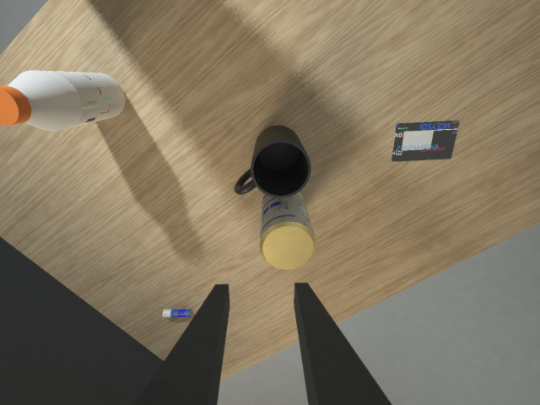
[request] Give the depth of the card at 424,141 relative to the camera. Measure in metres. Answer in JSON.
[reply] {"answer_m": 0.385}
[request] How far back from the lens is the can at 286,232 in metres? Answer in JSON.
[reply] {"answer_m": 0.304}
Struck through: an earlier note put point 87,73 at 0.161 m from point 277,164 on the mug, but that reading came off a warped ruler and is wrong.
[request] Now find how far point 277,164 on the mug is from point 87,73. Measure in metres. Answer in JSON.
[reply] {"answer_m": 0.251}
